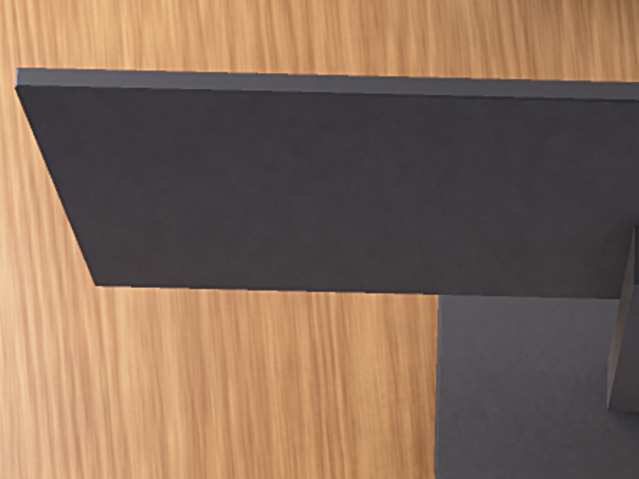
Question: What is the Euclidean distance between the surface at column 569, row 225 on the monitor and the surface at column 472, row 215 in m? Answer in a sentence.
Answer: Measured in 3D, the distance from the surface at column 569, row 225 on the monitor to the surface at column 472, row 215 is 0.04 m.

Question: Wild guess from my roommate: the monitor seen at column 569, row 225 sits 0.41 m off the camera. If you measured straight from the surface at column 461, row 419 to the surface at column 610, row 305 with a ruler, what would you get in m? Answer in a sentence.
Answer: From the surface at column 461, row 419 to the surface at column 610, row 305 it is 0.09 m.

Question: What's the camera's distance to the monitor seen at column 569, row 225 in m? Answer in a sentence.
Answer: Measured from the camera, the monitor seen at column 569, row 225 is 1.55 m away.

